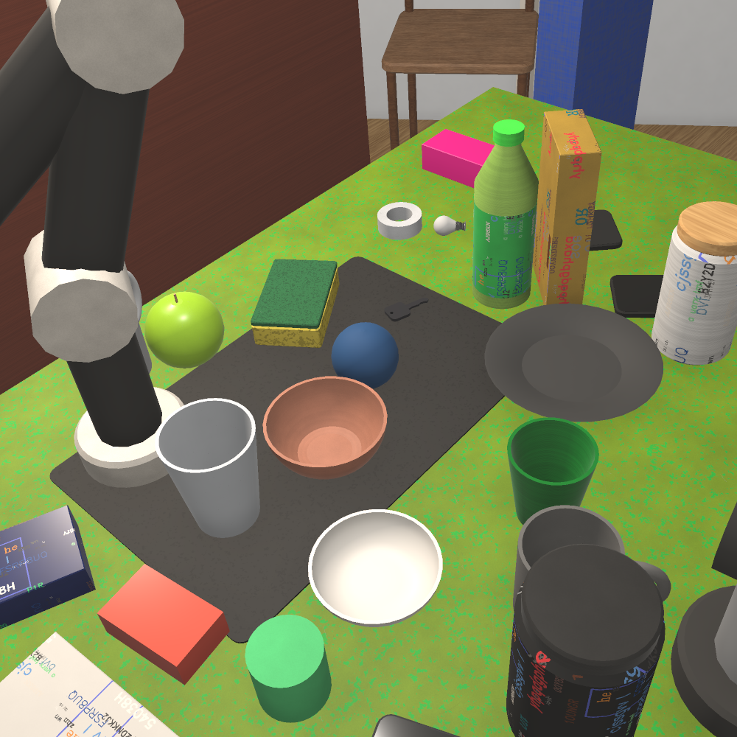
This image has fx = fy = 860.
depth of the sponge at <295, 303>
I'd estimate 91.7 centimetres.
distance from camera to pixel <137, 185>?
The camera is 127 centimetres from pixel <137, 185>.
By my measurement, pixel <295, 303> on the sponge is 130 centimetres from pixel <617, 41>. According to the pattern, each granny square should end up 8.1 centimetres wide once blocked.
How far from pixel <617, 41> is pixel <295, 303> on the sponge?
Straight line: 130 centimetres.
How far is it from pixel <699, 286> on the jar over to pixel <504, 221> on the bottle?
Straight line: 20.3 centimetres.
